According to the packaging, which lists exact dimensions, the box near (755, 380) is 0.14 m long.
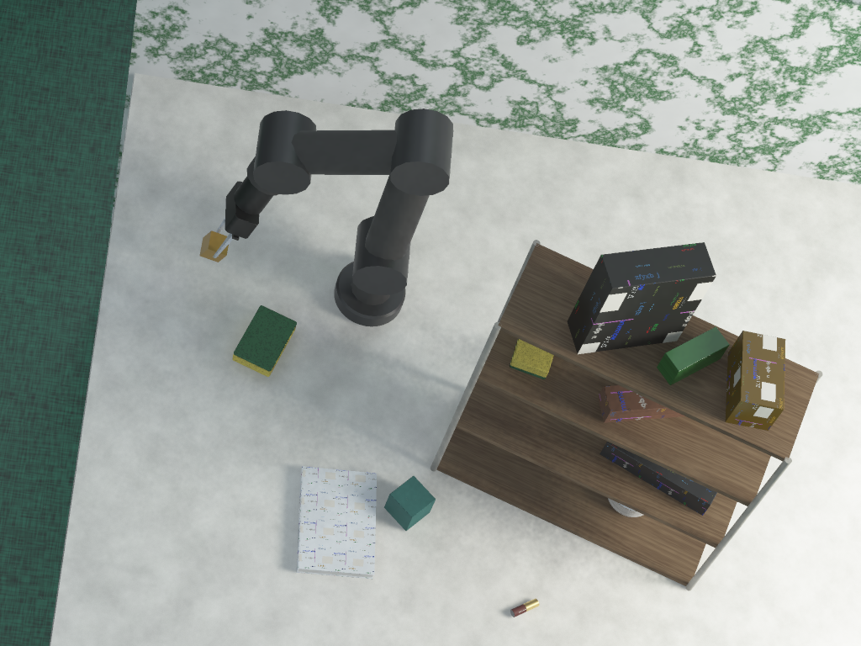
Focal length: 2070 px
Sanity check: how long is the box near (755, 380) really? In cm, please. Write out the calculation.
True span = 14.0 cm (from the question)
Answer: 14.0 cm
